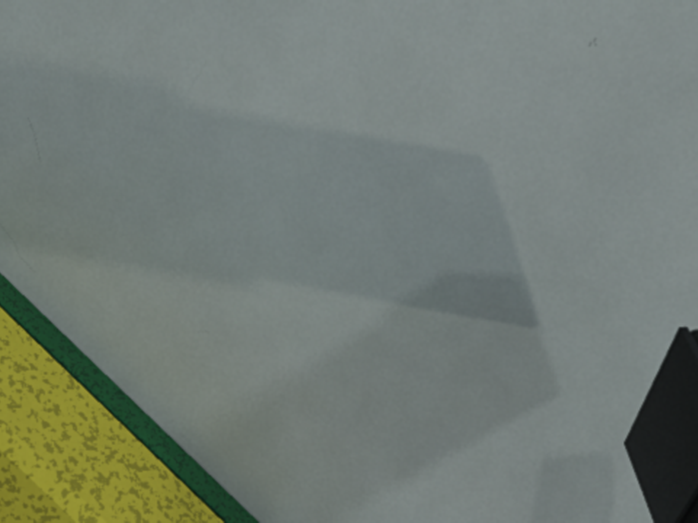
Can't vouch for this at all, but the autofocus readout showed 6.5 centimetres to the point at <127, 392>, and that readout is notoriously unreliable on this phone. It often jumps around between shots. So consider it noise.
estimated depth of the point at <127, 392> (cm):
13
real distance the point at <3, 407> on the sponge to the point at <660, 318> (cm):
10.2
